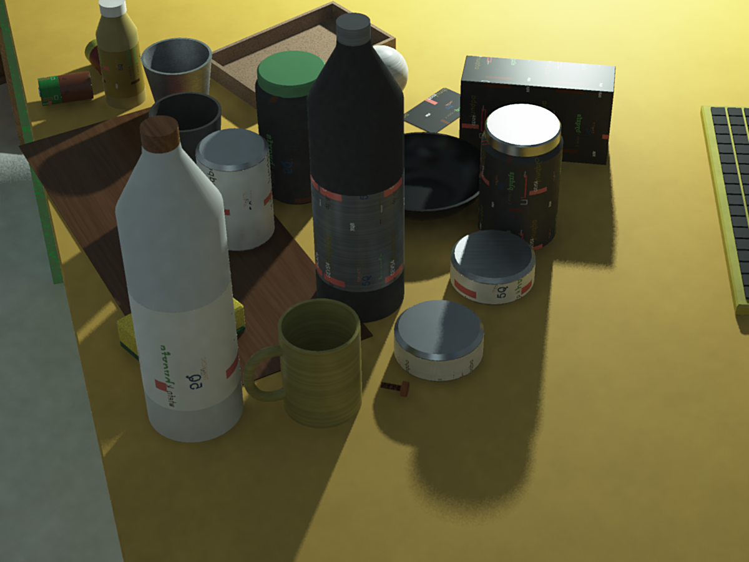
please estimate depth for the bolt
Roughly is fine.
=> 1.3 meters
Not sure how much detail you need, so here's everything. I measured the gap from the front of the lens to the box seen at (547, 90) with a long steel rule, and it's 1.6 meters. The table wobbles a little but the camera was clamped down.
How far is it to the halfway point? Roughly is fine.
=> 0.8 meters
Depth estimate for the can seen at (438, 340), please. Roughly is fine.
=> 1.4 meters
